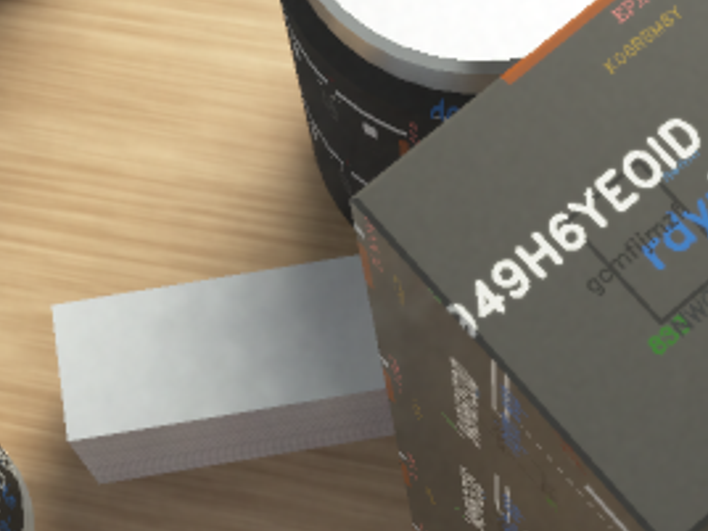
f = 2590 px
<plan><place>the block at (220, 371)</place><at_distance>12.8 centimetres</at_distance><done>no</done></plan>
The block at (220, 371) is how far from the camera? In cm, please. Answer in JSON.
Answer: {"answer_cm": 57}
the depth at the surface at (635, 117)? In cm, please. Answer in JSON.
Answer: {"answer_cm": 31.4}
